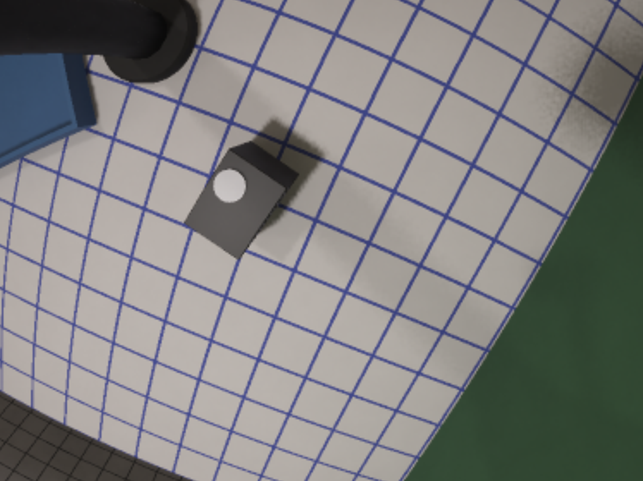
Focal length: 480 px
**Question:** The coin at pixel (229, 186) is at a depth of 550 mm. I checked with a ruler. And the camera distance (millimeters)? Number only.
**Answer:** 550

